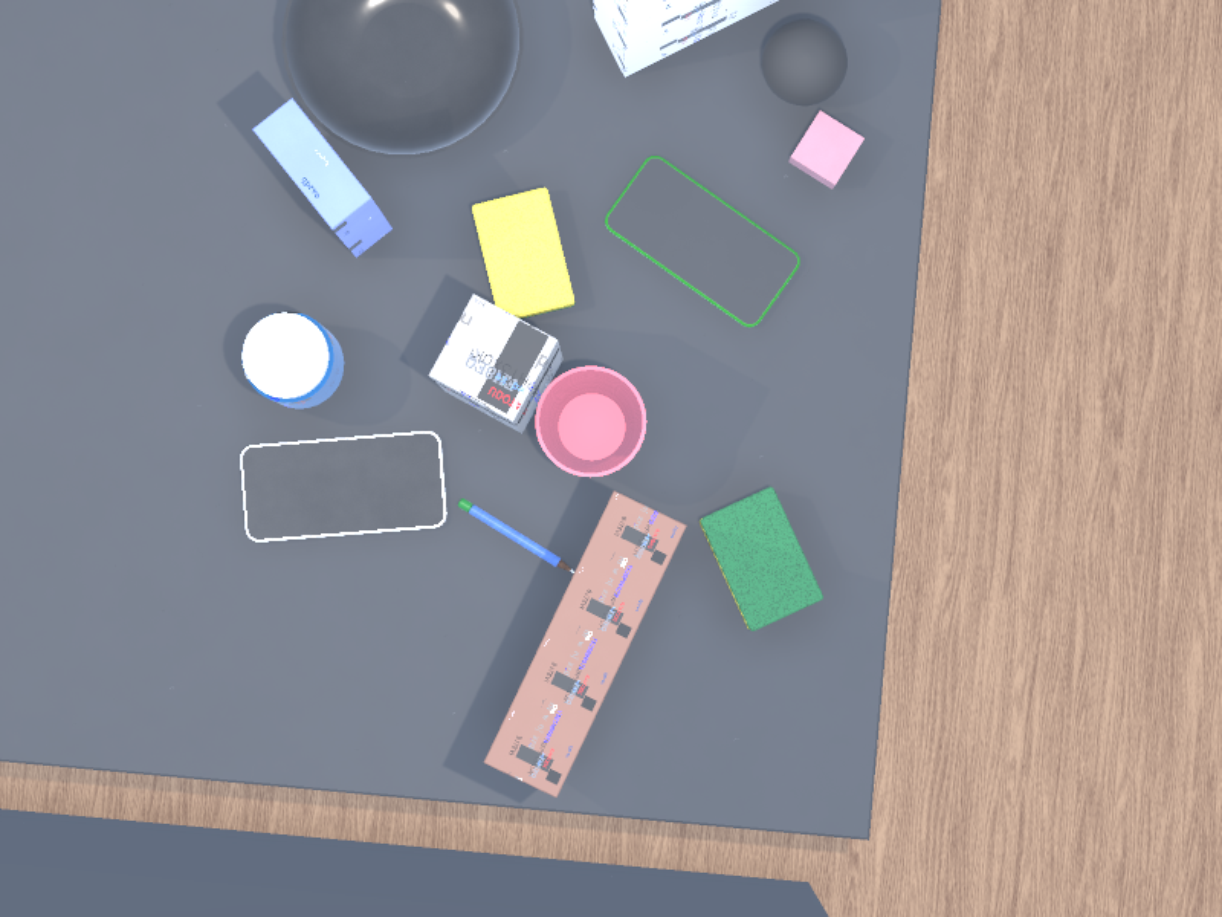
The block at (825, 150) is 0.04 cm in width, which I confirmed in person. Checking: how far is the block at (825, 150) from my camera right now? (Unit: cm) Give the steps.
0.04 cm can't be right, so I'll go by the picture.
Real size ≈ 4.2 cm
Edges: (803, 136), (849, 164)
Apparent size = sqrt((849 - 803)^2 + (164 - 136)^2) = 54 px
Focal length ≈ 2790 px
Depth = focal length * real size / apparent size = 2790 * 4.2 / 54 = 217.0 cm
